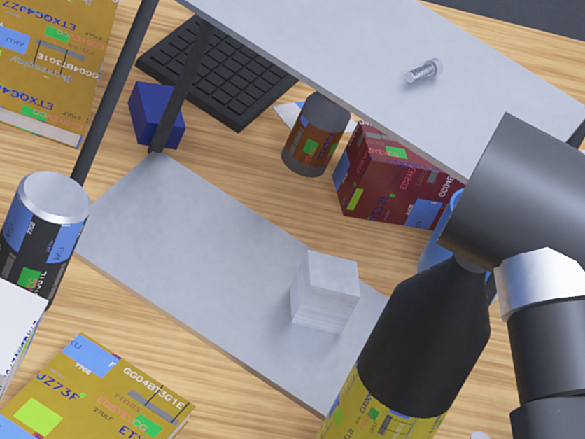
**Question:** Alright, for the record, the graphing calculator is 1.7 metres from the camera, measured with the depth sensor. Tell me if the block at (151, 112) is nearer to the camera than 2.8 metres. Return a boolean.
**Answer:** True

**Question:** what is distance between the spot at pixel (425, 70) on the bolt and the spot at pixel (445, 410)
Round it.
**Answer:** Roughly 0.3 metres.

